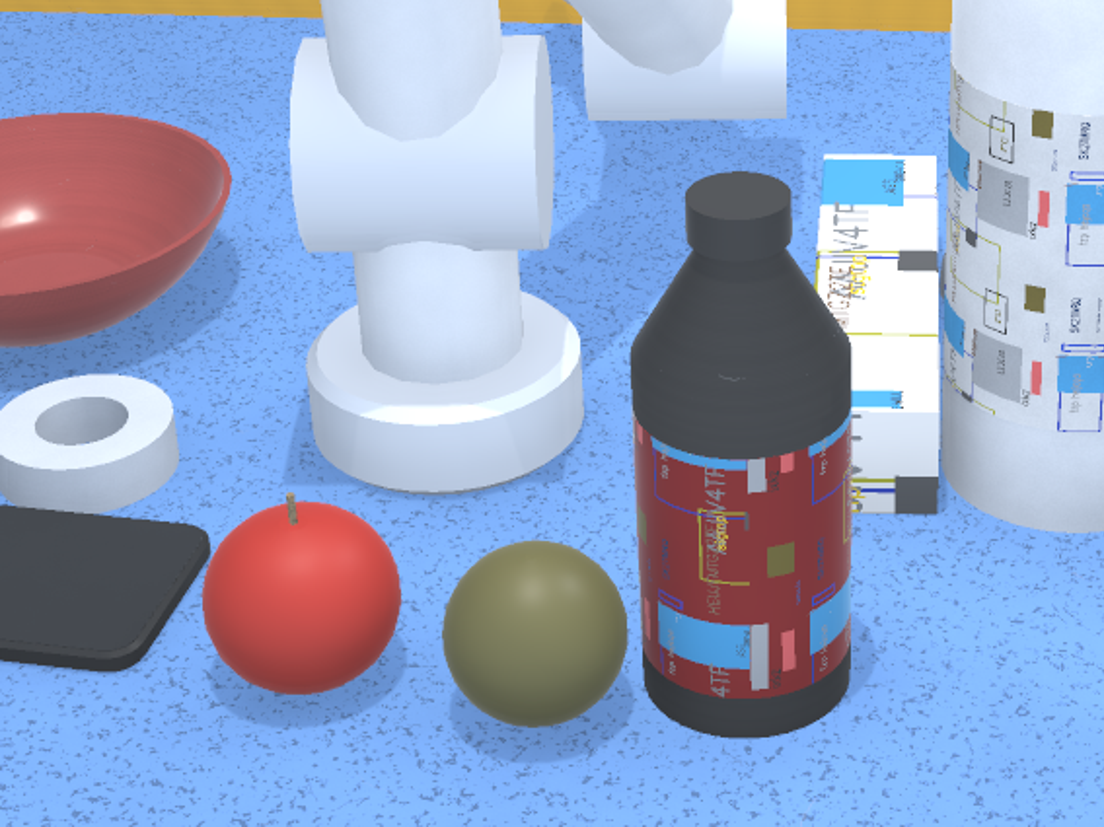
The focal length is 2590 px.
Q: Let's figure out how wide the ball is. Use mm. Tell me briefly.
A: 54 mm
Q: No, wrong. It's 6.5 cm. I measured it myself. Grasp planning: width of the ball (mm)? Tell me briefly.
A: 65 mm
